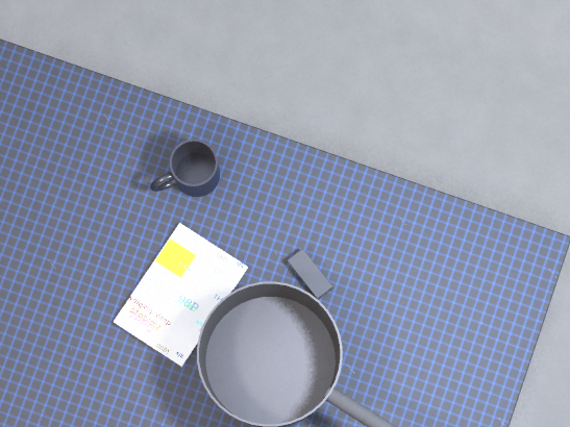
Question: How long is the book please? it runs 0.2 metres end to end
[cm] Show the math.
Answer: Real size = 20.0 cm, as given
So the length is 20.0 cm.
